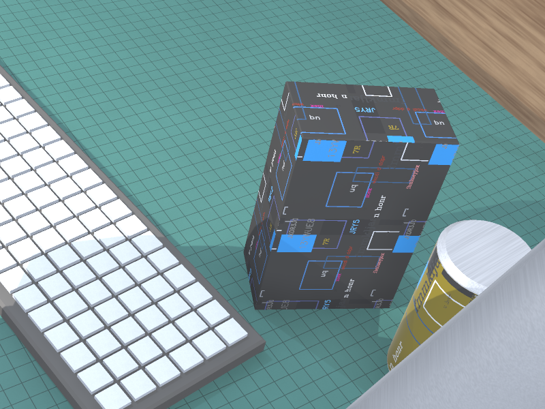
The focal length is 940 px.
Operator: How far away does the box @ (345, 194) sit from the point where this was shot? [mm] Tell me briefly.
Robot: Estimated at 601 mm.
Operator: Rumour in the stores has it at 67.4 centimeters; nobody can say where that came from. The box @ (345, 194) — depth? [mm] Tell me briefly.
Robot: Approximately 601 mm.
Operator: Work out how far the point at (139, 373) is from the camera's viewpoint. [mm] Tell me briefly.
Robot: Roughly 593 mm.
